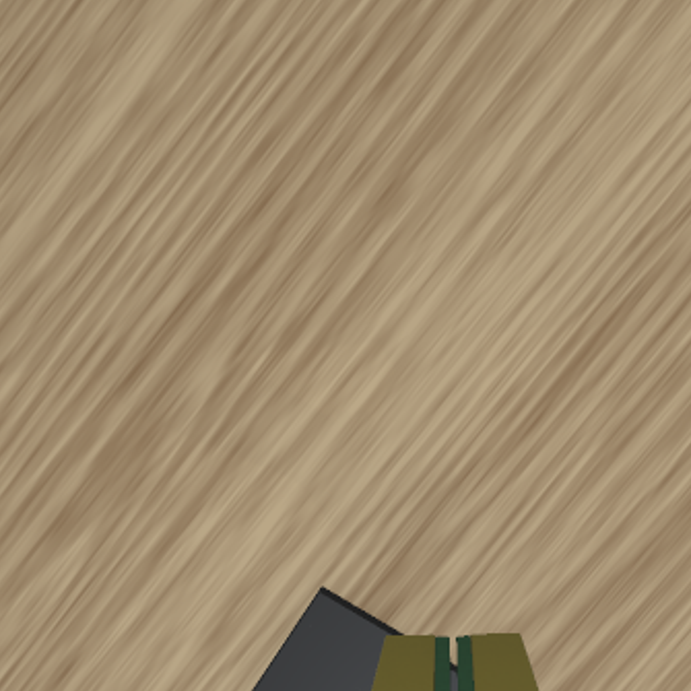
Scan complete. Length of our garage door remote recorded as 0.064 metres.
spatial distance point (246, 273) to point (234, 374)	0.019 metres
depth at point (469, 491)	0.121 metres
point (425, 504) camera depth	0.122 metres
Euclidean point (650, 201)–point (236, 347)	0.084 metres
